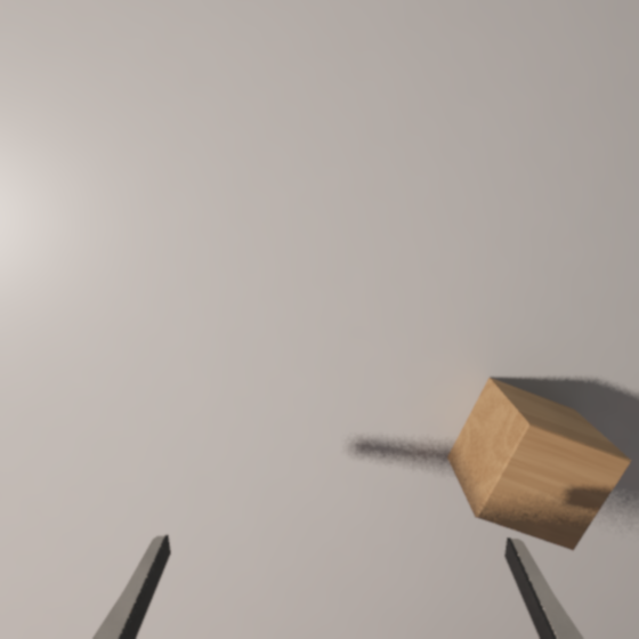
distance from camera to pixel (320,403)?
about 17.2 centimetres
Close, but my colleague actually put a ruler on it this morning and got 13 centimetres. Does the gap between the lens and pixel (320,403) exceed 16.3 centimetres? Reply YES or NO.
NO
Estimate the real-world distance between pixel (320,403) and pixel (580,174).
about 8.4 centimetres
